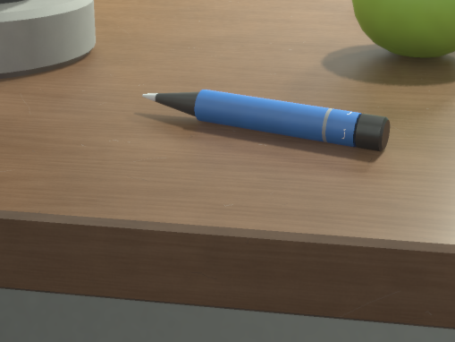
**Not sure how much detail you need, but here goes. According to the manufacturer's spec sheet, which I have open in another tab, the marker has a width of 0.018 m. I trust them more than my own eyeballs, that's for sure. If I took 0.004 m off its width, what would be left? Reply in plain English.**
Going by the figure you gave, it's 0.014 m.

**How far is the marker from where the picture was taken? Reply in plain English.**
Measured from the camera, the marker is 0.421 m away.

